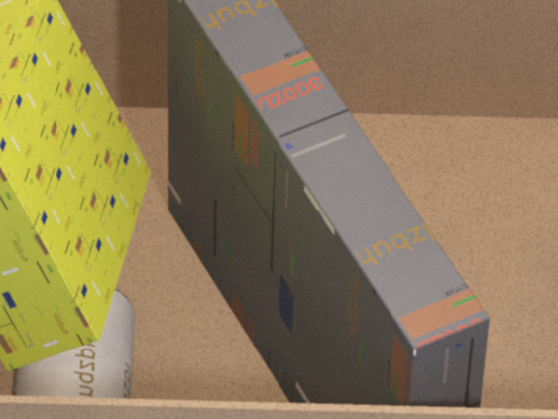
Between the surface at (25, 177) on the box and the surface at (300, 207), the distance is 0.6 ft.
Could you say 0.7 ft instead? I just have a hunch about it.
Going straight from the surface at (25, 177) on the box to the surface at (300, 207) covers 0.6 ft.
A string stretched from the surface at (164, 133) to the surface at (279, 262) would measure 0.8 ft.
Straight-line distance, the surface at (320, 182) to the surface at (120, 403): 0.6 ft.
